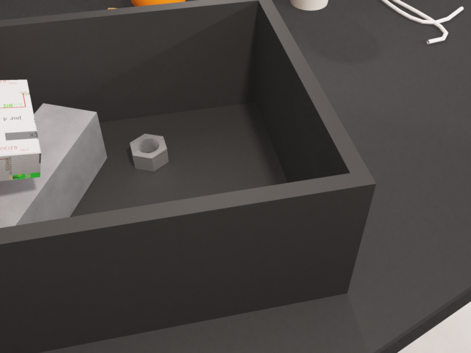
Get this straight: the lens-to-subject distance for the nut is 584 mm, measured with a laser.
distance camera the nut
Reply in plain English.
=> The camera is 584 mm from the nut.
